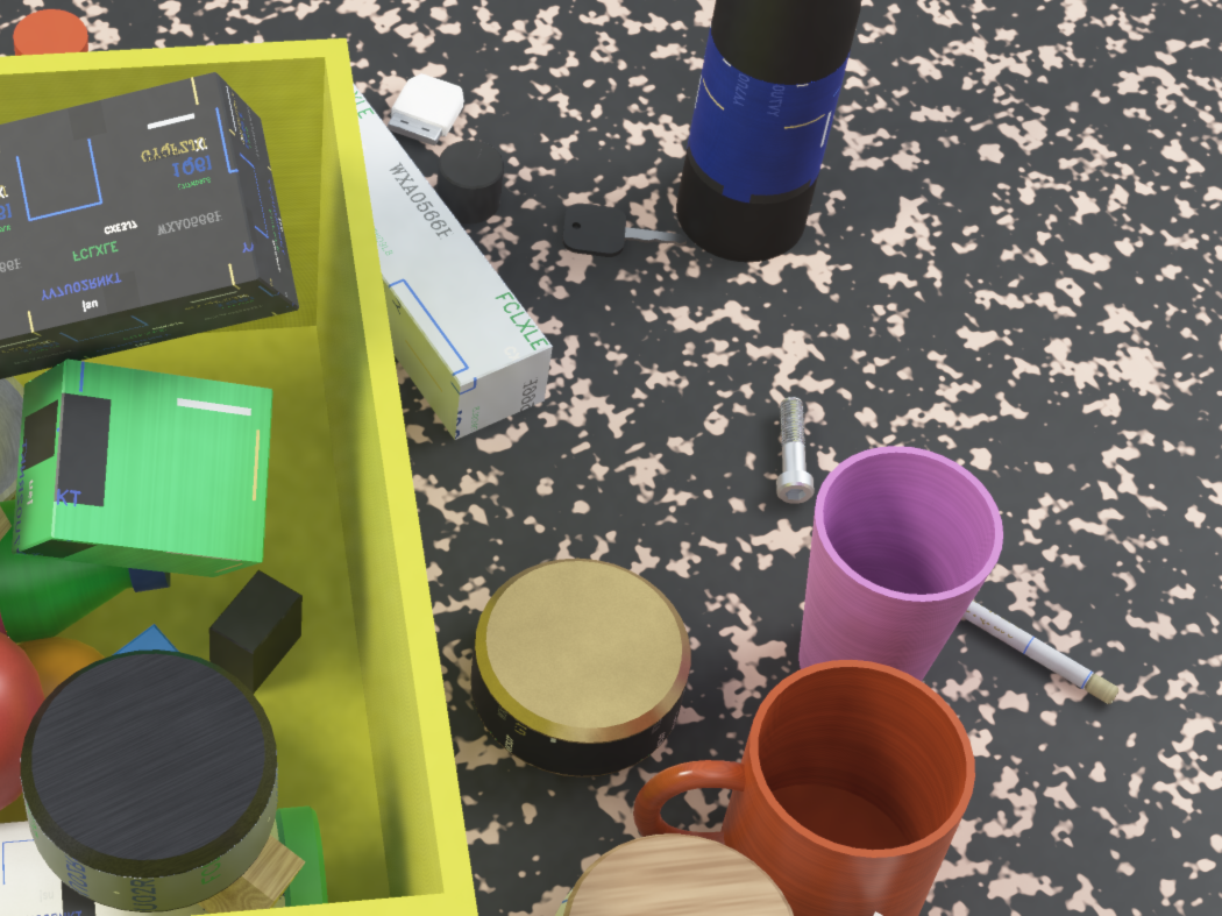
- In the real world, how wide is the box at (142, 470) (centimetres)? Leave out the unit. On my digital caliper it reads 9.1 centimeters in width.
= 9.1
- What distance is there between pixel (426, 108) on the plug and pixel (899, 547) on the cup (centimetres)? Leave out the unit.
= 32.7
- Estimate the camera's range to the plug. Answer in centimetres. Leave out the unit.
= 125.8
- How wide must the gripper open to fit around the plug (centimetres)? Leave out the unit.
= 2.9
